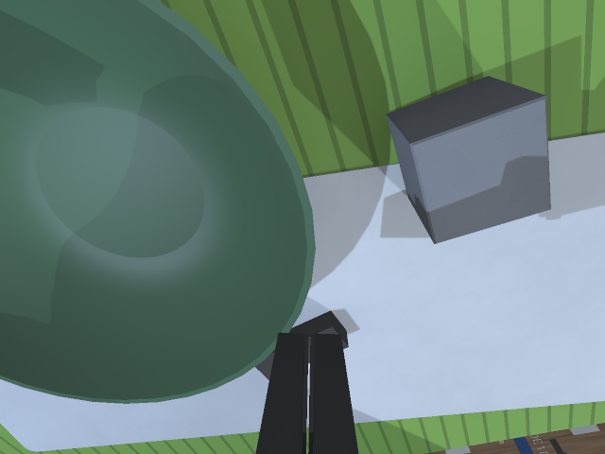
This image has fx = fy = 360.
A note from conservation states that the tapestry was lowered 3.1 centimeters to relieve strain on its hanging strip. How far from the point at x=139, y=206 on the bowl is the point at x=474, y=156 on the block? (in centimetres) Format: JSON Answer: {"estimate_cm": 15}
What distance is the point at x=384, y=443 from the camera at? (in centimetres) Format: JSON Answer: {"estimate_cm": 29.1}
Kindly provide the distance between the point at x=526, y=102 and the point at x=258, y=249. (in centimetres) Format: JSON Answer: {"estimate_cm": 11.7}
